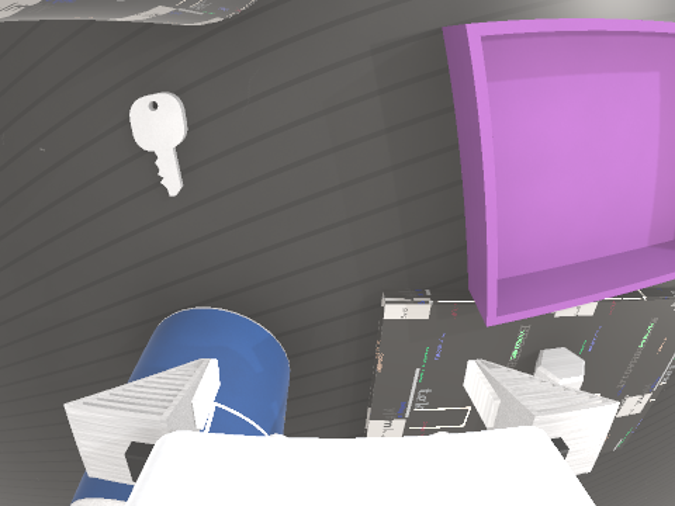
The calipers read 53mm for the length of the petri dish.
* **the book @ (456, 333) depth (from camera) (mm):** 185
